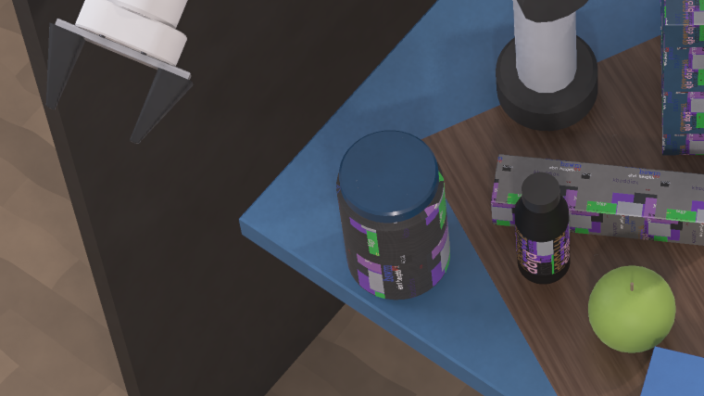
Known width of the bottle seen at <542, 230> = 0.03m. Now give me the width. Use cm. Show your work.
Real span = 3.0 cm (as stated)
No estimate is needed, so the answer is 3.0 cm.
